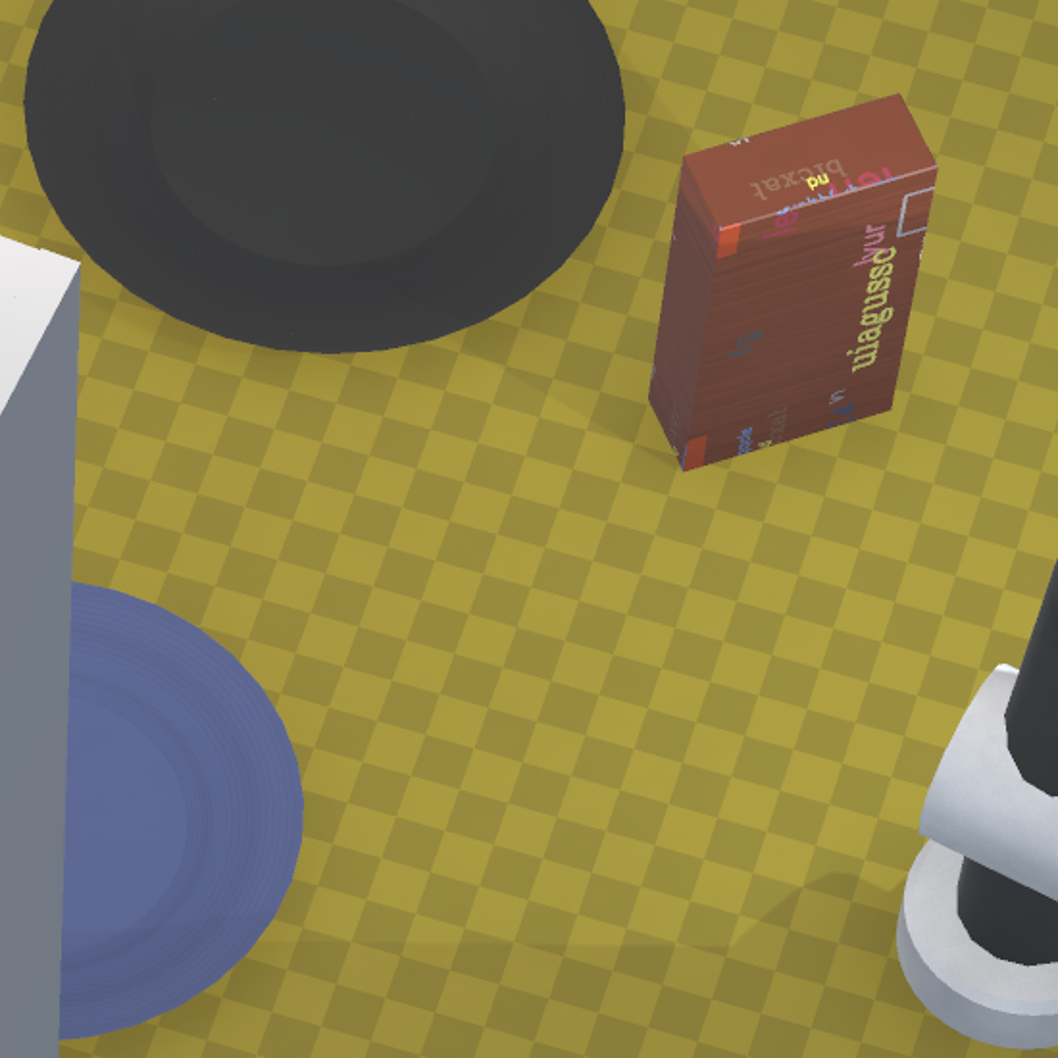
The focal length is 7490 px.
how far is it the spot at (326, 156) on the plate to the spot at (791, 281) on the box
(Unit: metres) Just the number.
0.26
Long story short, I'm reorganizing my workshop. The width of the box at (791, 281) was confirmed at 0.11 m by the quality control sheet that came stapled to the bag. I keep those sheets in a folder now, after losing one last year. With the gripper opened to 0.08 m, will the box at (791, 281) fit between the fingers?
no
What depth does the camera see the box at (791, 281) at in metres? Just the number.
3.14
